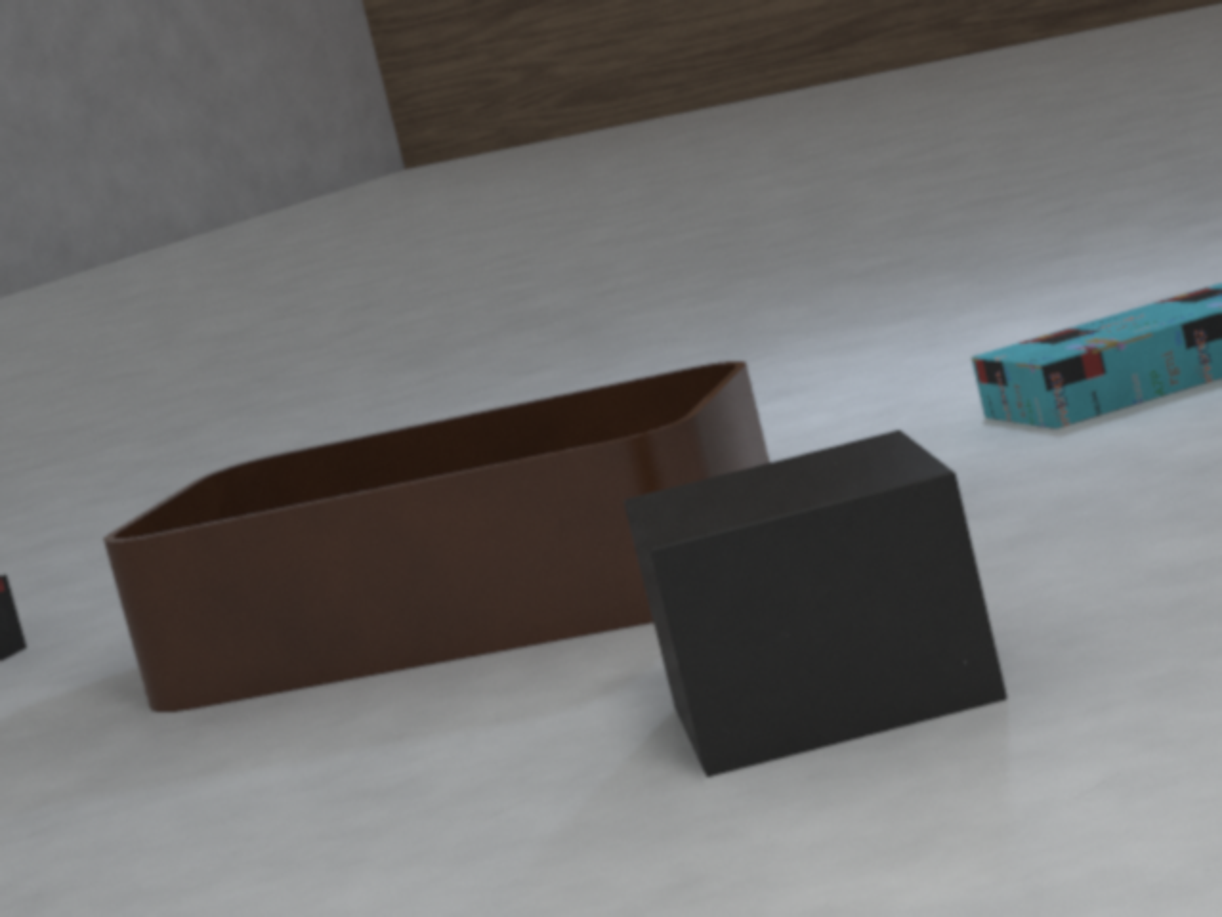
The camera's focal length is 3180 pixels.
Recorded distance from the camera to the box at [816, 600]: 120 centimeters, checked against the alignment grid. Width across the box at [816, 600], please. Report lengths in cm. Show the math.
Distance from the camera ≈ 120.0 cm (from the question)
Opposite edges: (659, 640), (975, 559)
Apparent span = √((975 - 659)² + (640 - 559)²) = 326 px
Actual span = distance from the camera · apparent span / focal length = 120.0 · 326 / 3180 = 12.3 cm
